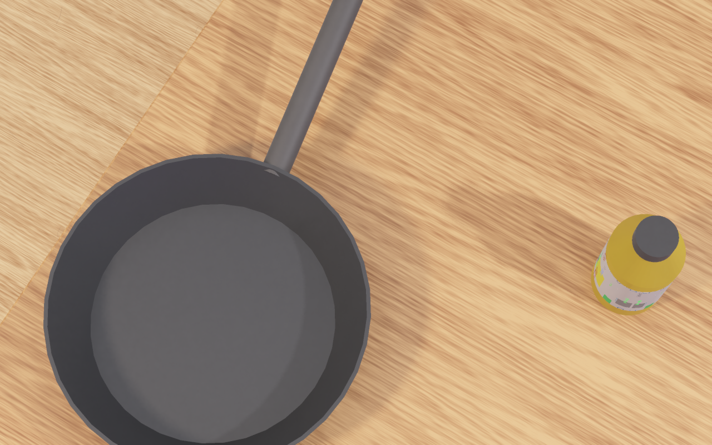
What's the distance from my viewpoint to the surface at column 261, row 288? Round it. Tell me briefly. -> It's roughly 43 inches from the lens.
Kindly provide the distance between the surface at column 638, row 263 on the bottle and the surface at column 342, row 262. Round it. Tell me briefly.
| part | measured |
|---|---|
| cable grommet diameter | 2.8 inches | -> I get 9 inches.
